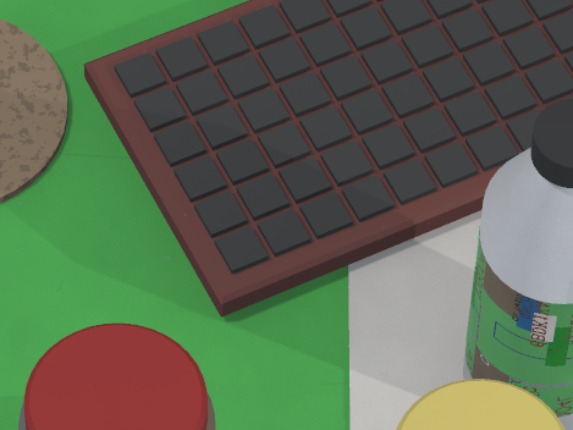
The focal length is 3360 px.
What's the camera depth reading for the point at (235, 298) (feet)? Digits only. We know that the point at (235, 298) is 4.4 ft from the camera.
4.4
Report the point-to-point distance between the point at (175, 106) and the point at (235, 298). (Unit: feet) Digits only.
0.3
